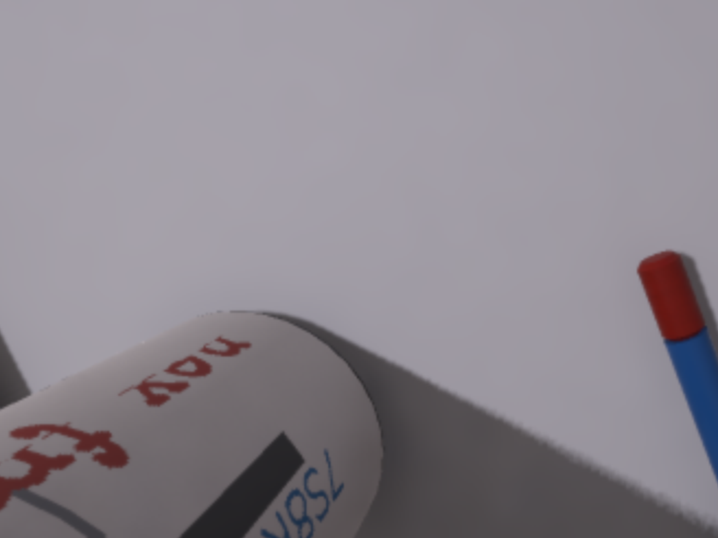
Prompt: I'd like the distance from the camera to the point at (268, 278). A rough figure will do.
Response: The point at (268, 278) sits about 13 cm away.

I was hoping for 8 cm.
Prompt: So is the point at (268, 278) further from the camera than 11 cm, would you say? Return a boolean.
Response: True

